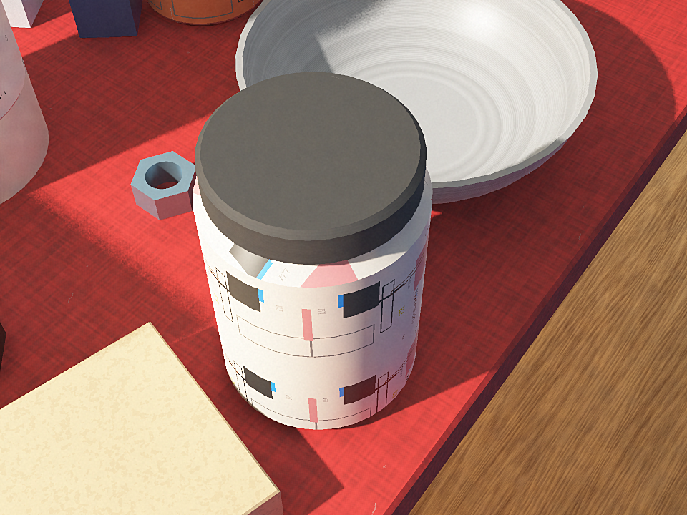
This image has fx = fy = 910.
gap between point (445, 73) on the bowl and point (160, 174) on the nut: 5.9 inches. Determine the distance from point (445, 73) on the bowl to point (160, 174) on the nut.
5.9 inches.
